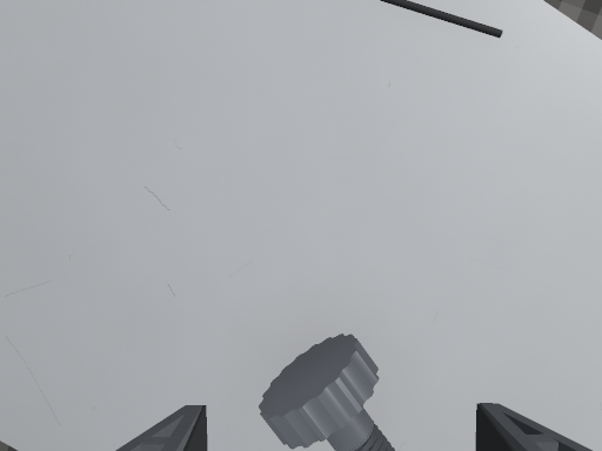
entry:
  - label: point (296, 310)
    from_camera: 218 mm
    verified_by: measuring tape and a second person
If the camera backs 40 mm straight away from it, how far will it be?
258 mm
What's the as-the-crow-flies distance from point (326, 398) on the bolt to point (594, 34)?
about 177 mm
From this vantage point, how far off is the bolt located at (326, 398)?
about 174 mm
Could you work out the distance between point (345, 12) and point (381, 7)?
about 15 mm
